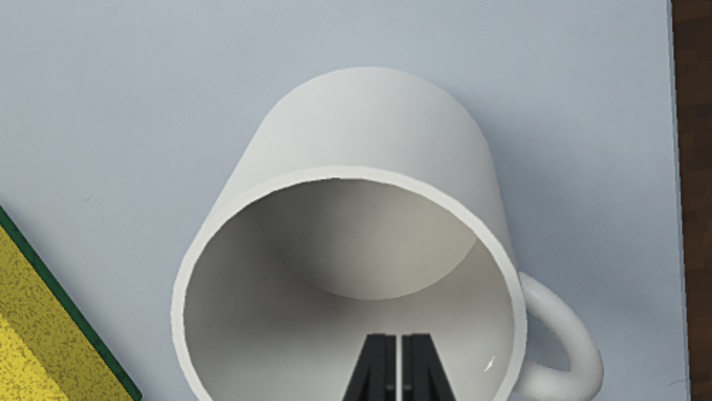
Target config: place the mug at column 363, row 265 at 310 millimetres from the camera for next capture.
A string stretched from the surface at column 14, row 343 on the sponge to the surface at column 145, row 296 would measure 50 millimetres.
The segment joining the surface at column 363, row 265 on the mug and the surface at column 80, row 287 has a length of 106 millimetres.
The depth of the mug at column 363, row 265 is 309 millimetres.
